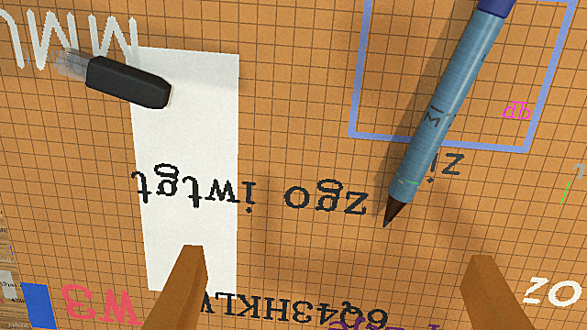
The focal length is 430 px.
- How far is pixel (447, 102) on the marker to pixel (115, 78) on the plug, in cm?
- About 15.2 cm.
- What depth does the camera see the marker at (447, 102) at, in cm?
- About 19.2 cm.
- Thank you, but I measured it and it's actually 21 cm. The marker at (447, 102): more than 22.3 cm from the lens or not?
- No.
